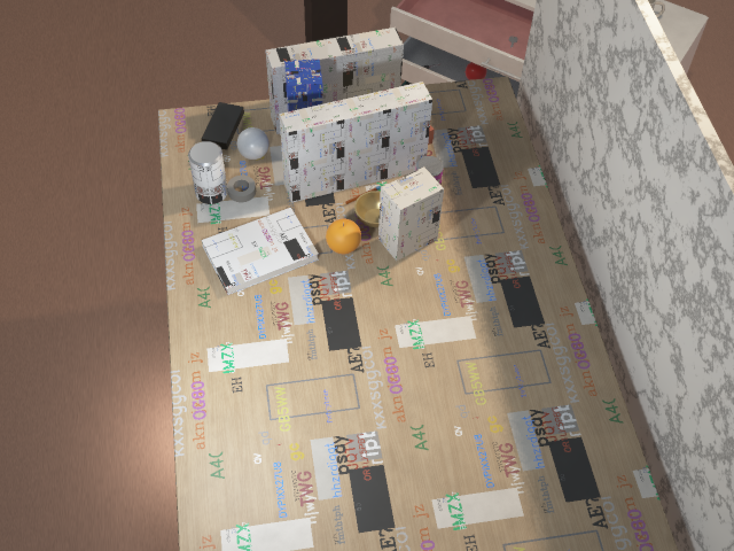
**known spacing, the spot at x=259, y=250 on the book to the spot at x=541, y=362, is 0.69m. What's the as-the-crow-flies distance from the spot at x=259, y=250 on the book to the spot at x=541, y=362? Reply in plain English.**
The 3D distance between the spot at x=259, y=250 on the book and the spot at x=541, y=362 comes to 0.69m.

